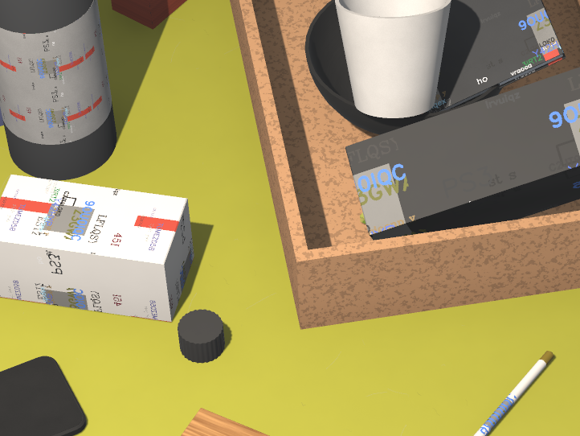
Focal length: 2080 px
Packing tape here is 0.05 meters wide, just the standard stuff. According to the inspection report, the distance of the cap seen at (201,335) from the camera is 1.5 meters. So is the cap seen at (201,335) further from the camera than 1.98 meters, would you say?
No

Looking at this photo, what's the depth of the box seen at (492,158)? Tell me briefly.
1.5 meters from the camera.

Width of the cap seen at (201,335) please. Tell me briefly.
0.03 meters wide.

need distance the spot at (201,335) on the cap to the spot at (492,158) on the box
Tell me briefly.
I get 0.25 meters.

